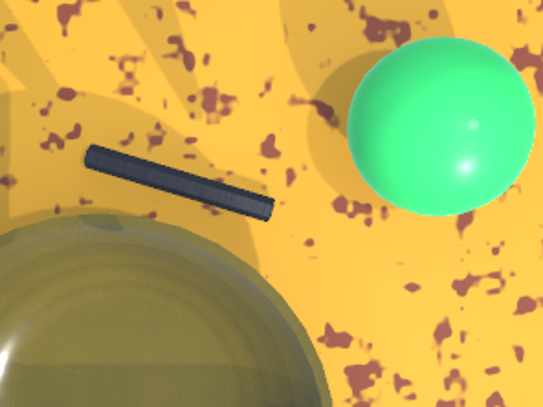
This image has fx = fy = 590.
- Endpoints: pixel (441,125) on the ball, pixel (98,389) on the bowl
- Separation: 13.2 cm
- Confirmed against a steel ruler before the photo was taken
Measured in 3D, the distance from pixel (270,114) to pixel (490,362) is 10.9 cm.
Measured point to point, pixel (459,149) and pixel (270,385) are 9.1 cm apart.
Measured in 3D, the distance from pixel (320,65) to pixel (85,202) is 8.7 cm.
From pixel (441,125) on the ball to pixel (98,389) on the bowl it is 13.2 cm.
